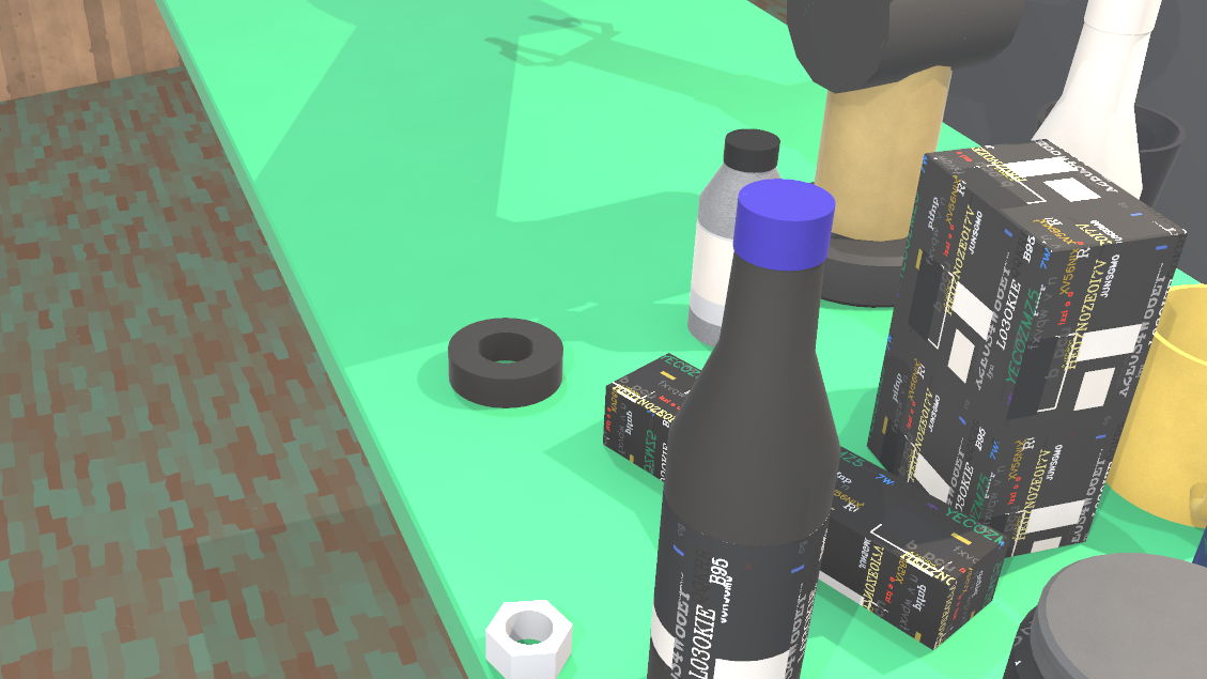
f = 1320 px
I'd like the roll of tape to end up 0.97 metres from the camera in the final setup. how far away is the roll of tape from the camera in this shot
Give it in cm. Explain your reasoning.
True size ≈ 6.3 cm
Edges: (448, 363), (562, 363)
Size in pixels = 562 - 448 = 114 px
Depth = focal length * true size / size in pixels = 1320 * 6.3 / 114 = 72.9 cm
